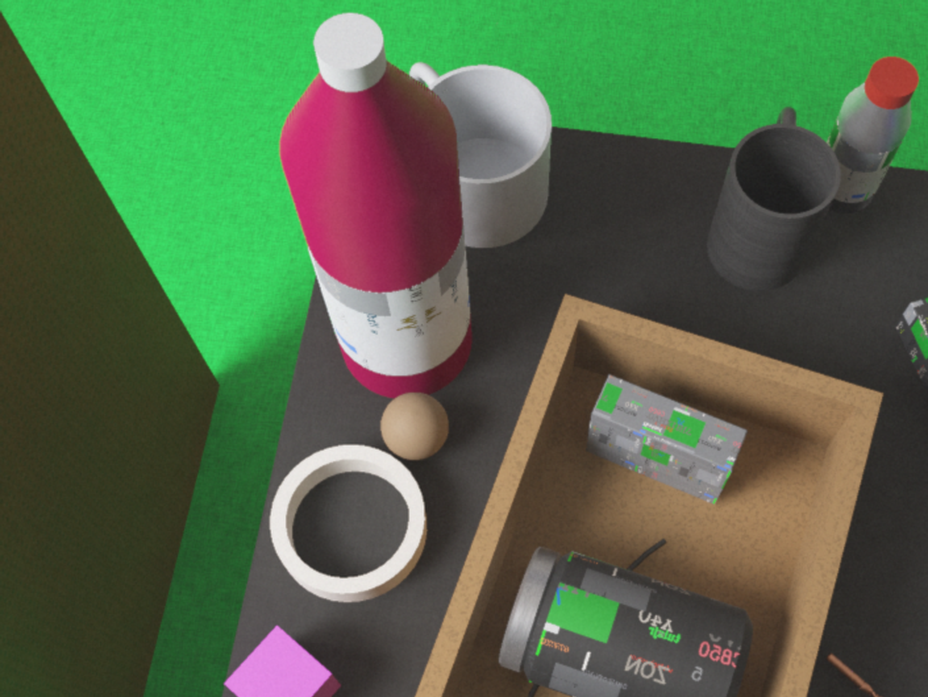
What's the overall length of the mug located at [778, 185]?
11.6 cm
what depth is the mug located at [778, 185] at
82.9 cm
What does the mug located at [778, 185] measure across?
6.6 cm
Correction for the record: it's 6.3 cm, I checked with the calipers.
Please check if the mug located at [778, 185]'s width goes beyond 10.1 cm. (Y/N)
N
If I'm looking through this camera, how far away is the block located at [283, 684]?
65.7 cm
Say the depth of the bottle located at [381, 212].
55.7 cm
